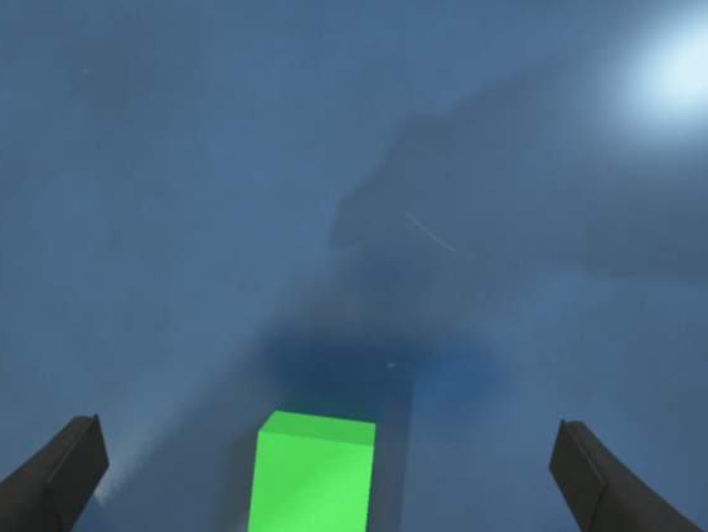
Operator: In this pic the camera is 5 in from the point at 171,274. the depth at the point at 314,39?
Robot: 4.9 in
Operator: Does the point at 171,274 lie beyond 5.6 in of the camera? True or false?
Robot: false
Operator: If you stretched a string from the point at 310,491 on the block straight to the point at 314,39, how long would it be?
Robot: 4.6 in
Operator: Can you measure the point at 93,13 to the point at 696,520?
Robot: 8.4 in
